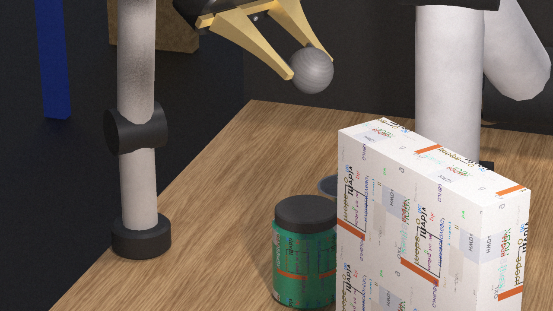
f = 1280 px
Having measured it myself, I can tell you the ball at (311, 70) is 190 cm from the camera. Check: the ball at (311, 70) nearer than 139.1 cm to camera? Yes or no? no
